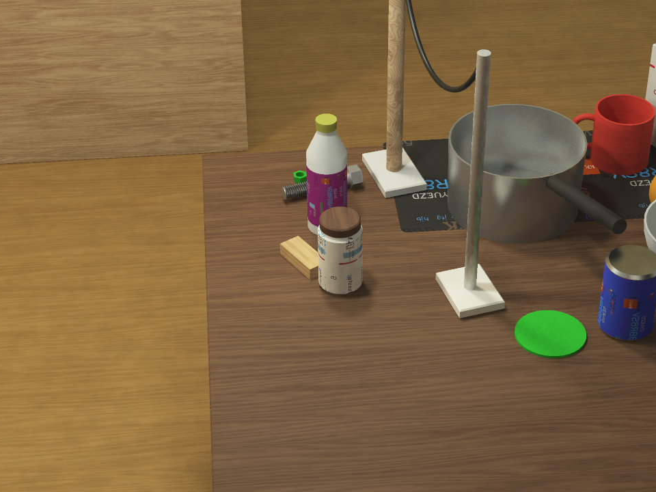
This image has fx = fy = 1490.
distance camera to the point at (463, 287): 2.04 m.
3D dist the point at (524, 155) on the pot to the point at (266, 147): 1.33 m.
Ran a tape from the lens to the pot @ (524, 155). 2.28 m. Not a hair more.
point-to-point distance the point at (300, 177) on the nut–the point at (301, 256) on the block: 0.21 m.
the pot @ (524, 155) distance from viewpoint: 2.28 m.
